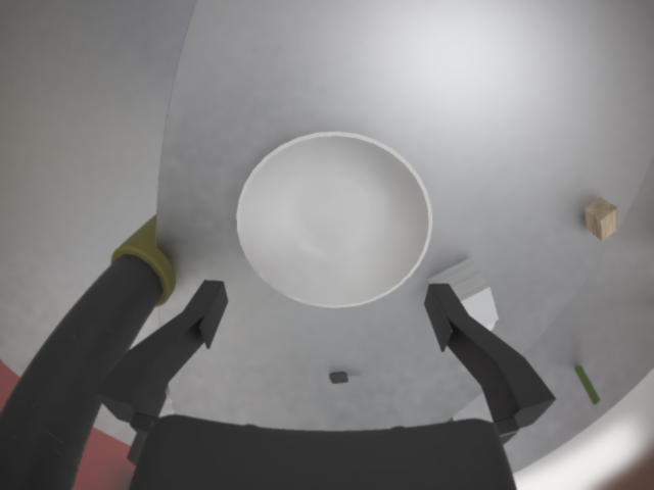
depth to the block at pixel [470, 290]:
25.1 cm
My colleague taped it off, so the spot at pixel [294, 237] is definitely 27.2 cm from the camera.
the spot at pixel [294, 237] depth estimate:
27.2 cm
